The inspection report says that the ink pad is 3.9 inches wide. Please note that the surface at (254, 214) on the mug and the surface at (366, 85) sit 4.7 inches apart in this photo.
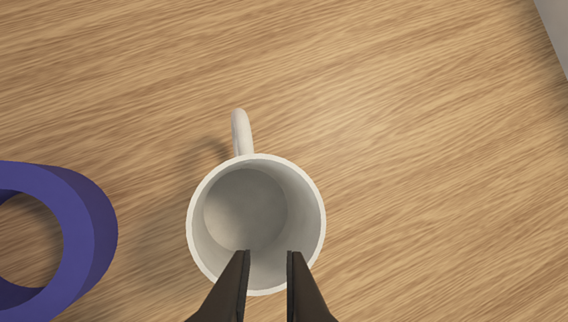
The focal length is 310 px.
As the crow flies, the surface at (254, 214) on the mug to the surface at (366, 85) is 4.7 inches.
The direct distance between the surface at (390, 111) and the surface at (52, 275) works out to 9.3 inches.
